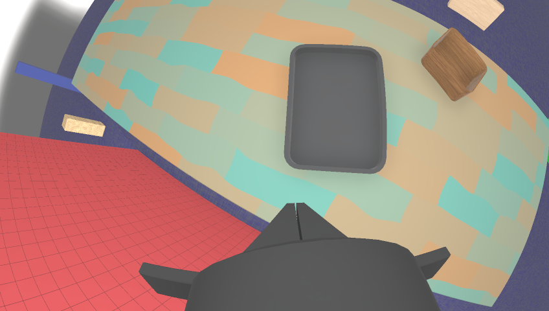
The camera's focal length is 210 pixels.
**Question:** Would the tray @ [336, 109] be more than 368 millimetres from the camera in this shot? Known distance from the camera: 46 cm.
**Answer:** yes

